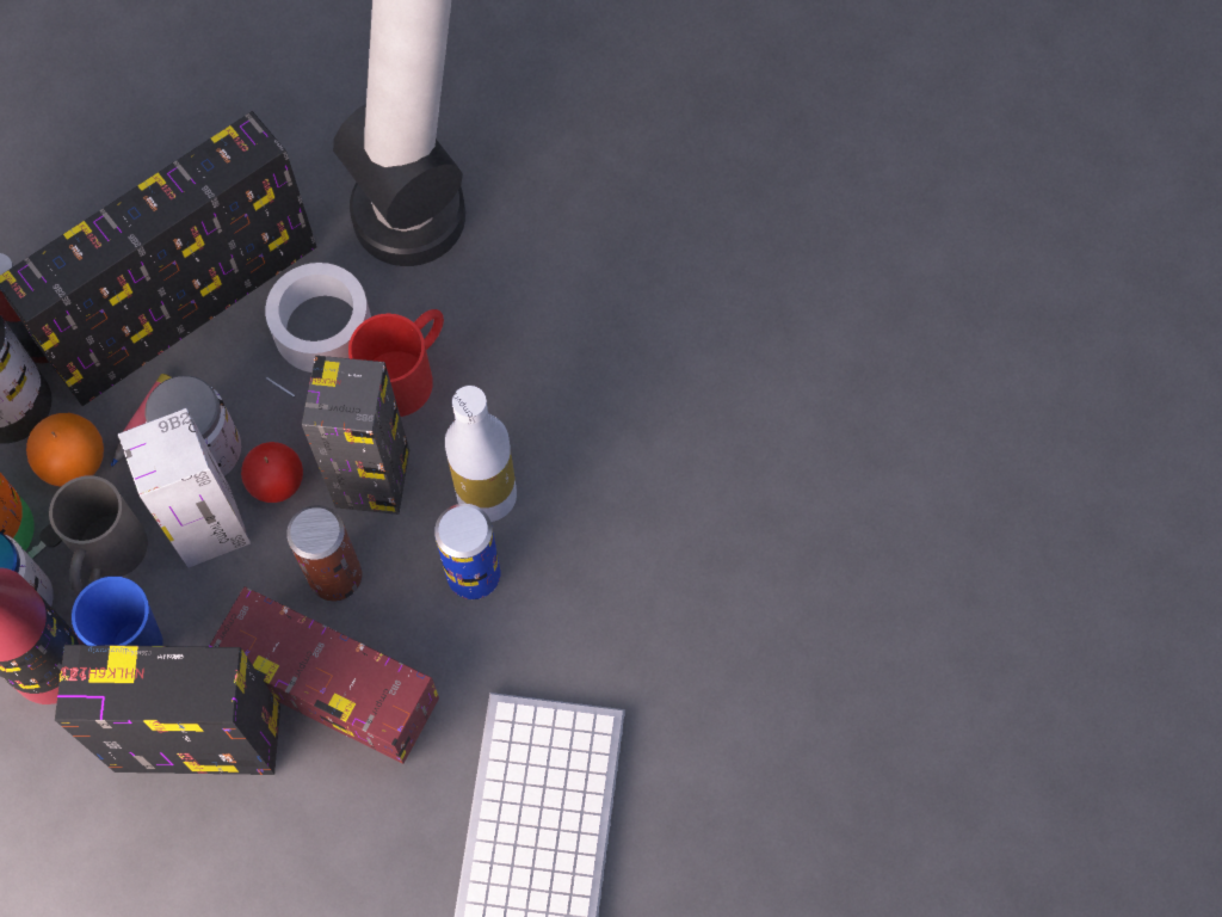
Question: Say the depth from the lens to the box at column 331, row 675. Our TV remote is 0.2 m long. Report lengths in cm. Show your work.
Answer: Real span ≈ 21.0 cm
Opposite edges: (223, 623), (424, 724)
Span in pixels = √((424 - 223)² + (724 - 623)²) = 225 px
Focal length ≈ 1870 px
Distance = focal length × real span / span in pixels = 1870 × 21.0 / 225 = 174.5 cm
